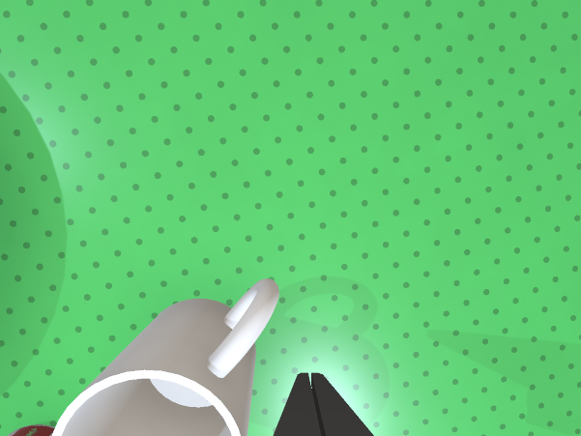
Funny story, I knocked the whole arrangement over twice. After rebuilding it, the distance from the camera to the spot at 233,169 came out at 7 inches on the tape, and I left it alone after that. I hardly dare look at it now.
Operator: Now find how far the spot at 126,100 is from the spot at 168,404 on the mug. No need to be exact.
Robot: 7 inches.
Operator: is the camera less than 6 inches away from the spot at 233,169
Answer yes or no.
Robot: No.
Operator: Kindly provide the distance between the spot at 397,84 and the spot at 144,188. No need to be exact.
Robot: 6 inches.
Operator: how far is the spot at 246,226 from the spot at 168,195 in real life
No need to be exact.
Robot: 2 inches.
